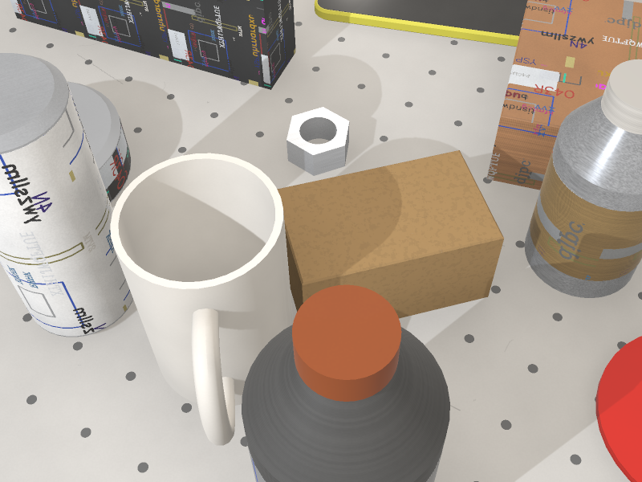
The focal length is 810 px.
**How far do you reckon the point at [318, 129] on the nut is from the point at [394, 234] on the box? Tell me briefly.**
About 120 millimetres.

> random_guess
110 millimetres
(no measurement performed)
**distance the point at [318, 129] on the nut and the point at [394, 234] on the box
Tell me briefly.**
Approximately 120 millimetres.

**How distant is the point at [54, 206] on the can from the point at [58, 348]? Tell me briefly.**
It's about 99 millimetres.

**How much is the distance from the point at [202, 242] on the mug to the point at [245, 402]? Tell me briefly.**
roughly 127 millimetres

